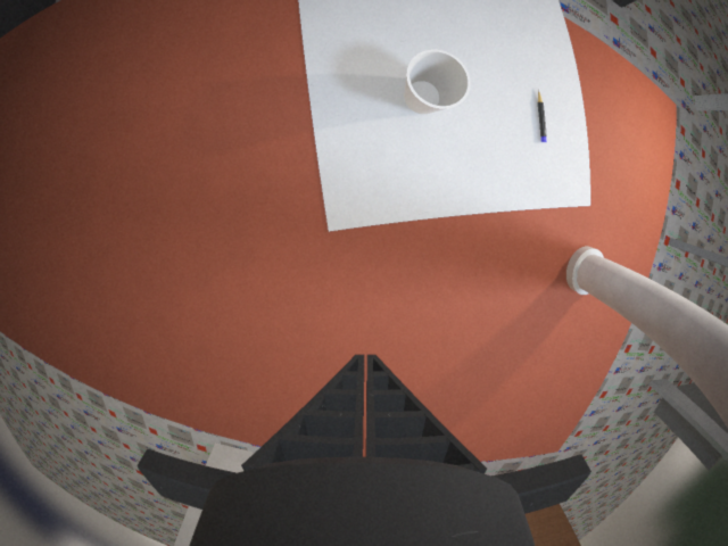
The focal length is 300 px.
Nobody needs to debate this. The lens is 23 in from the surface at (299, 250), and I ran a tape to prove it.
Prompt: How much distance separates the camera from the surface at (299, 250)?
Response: 23 in

